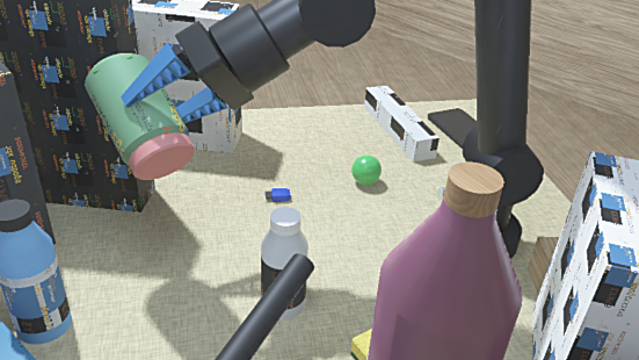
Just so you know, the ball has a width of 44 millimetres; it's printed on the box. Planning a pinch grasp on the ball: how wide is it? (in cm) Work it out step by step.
Actual size = 4.4 cm, as given
Answer: 4.4 cm
